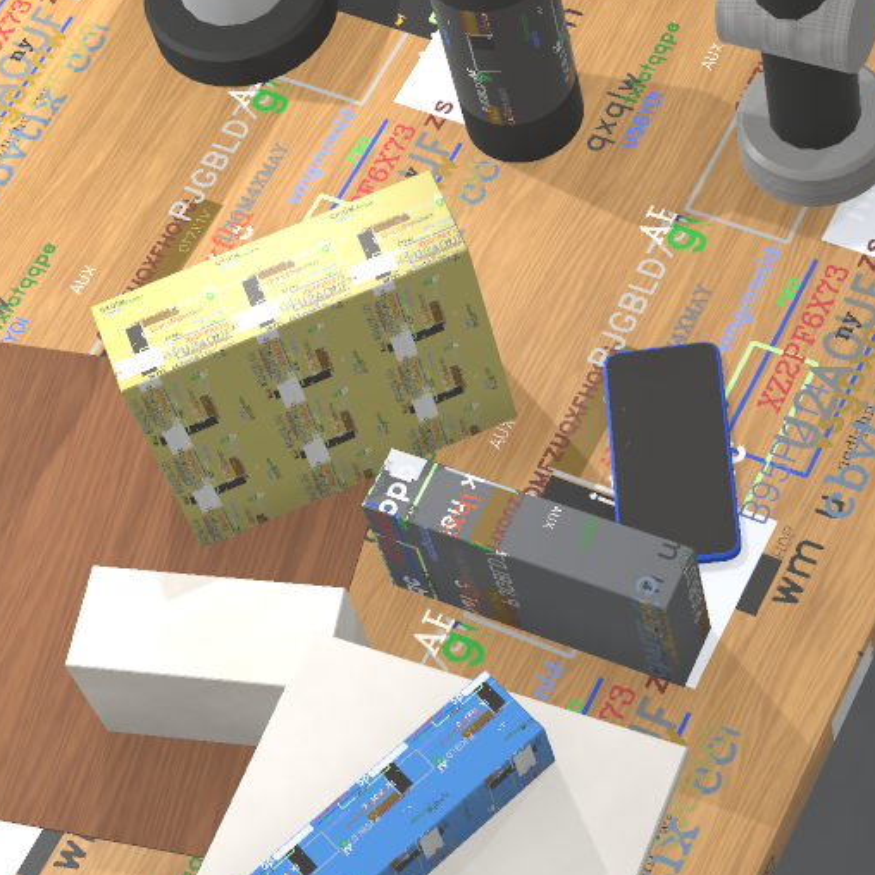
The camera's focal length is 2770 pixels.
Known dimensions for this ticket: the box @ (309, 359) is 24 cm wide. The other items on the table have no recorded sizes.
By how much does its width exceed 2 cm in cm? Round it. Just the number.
22
